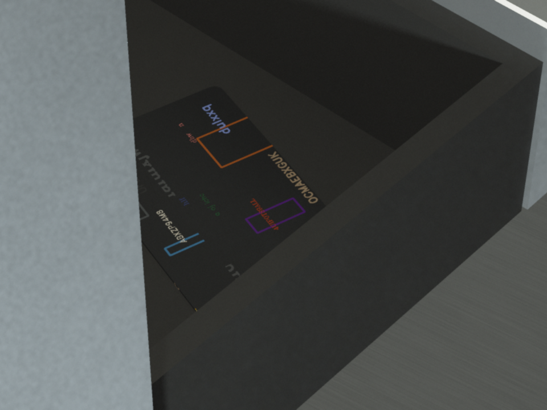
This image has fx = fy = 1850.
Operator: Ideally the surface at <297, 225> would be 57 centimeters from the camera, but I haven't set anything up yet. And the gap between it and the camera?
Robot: 54.9 centimeters
